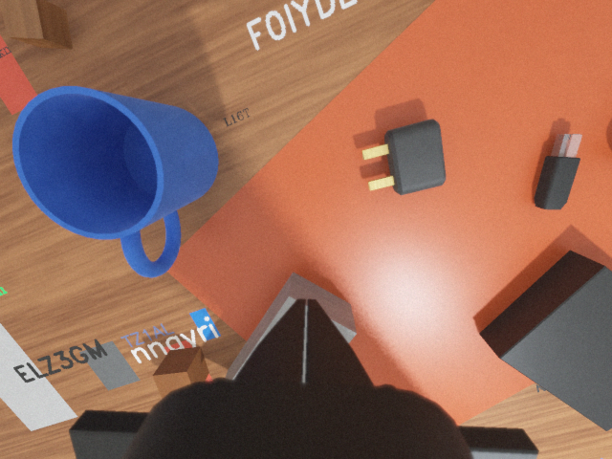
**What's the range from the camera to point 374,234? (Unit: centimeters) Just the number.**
22.8

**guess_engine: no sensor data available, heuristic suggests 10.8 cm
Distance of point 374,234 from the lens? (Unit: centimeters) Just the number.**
22.8

